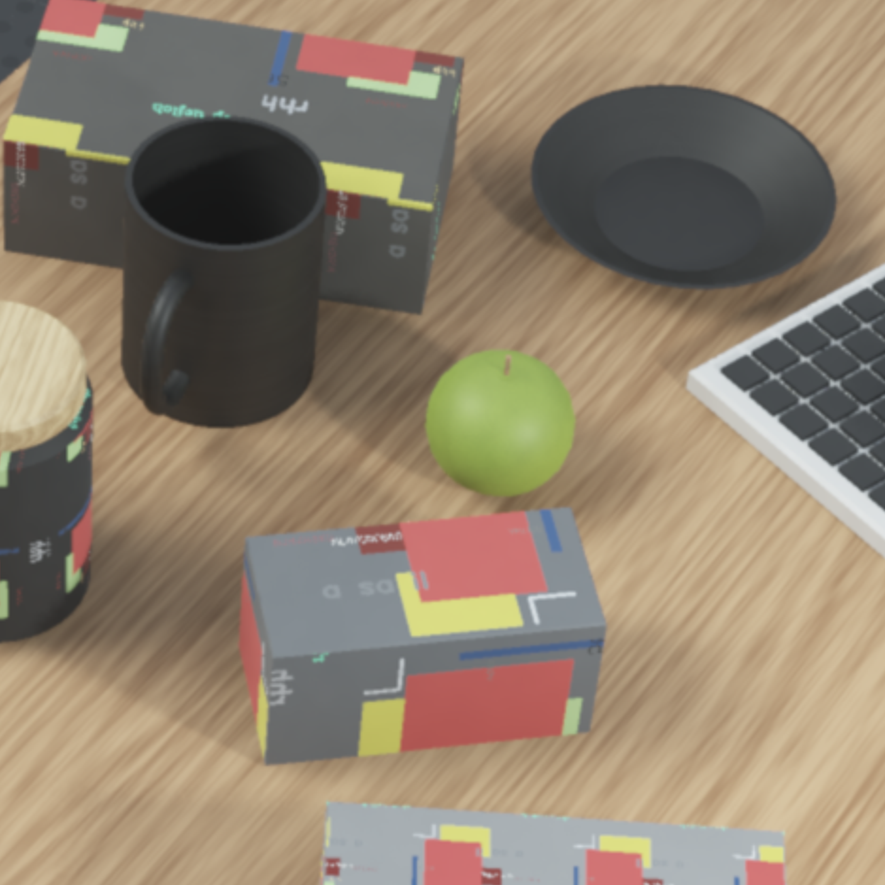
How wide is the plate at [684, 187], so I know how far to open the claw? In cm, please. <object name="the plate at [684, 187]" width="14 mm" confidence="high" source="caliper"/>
Roughly 14 centimeters. The 14 mm figure must have the wrong number or unit.
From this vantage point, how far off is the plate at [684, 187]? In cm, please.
Roughly 184 centimeters
